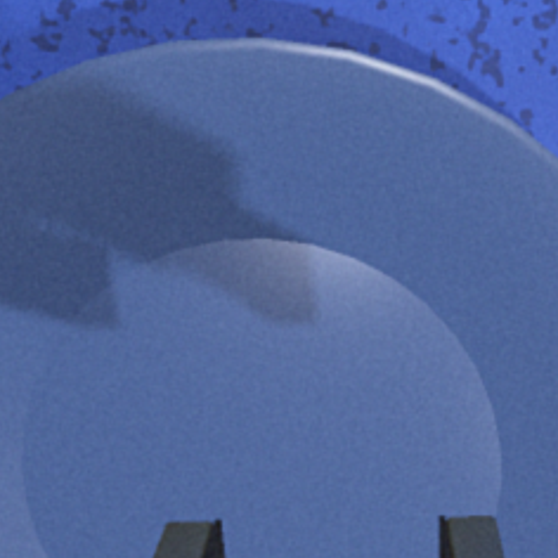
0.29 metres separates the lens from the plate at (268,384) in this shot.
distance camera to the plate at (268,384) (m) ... 0.29
